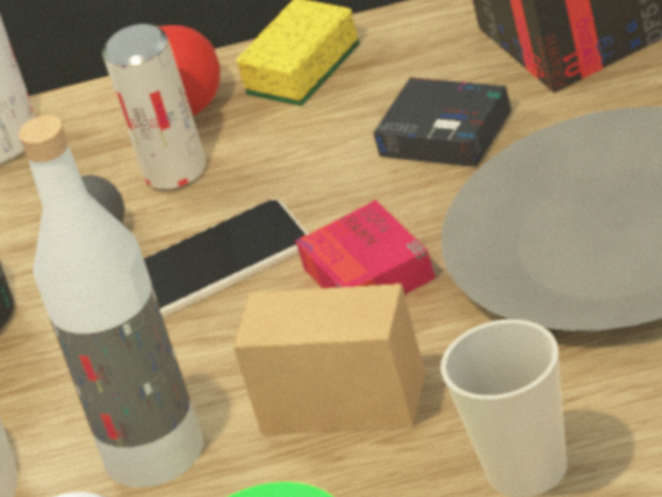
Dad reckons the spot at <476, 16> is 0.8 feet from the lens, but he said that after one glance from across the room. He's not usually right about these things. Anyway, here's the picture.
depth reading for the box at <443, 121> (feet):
8.1
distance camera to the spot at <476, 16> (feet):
8.5
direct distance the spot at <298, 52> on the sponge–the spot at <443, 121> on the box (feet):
0.5
